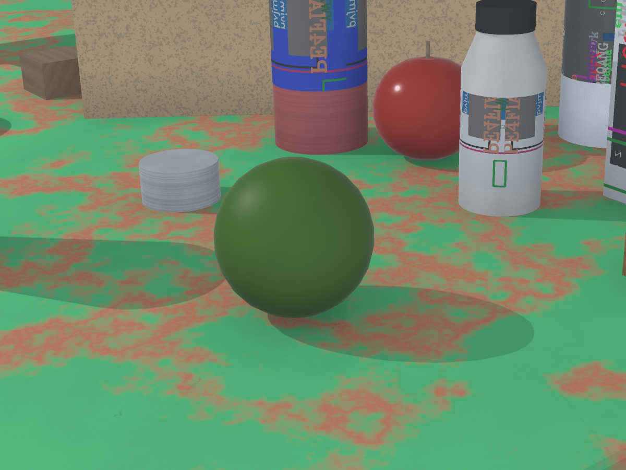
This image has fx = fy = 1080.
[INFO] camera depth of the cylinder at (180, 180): 572 mm.
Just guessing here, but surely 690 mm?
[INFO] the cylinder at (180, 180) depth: 572 mm.
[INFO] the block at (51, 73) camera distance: 813 mm.
